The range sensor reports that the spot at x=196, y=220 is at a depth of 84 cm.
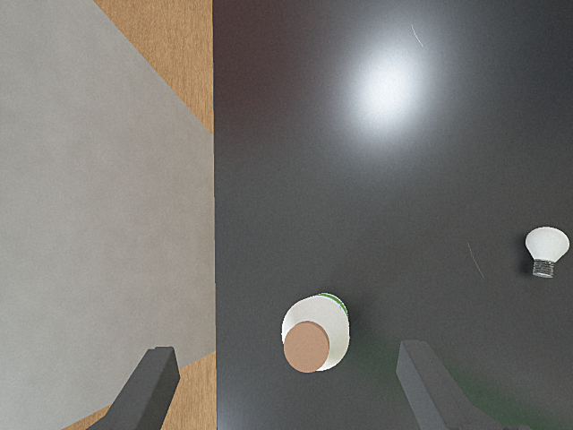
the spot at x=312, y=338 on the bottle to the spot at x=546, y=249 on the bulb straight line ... 23 cm
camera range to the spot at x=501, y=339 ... 24.3 cm
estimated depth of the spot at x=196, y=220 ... 84 cm
